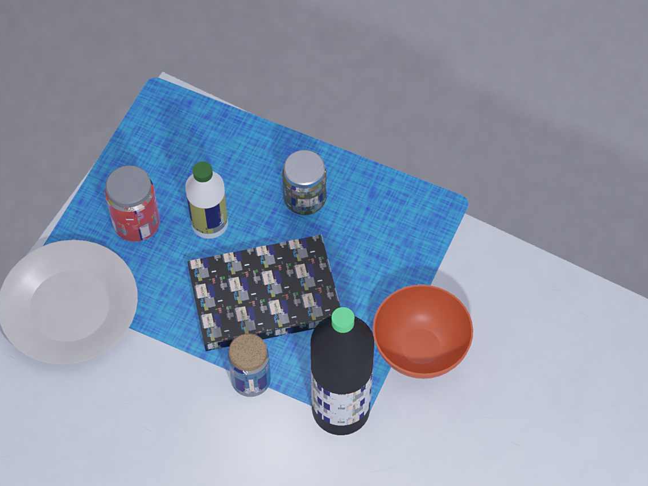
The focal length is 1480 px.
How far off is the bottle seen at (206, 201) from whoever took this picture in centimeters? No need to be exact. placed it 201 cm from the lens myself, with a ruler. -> 201 cm.
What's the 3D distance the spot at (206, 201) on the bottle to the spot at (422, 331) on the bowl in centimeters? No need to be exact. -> Around 34 cm.
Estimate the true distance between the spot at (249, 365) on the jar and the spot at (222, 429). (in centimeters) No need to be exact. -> Around 11 cm.
